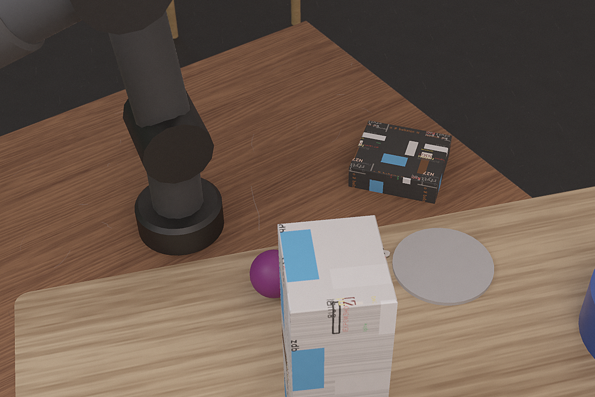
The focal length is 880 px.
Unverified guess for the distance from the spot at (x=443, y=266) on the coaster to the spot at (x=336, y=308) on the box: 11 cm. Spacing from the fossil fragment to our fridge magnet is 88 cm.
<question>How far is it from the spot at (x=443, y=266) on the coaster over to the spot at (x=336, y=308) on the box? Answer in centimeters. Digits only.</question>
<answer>29.9</answer>
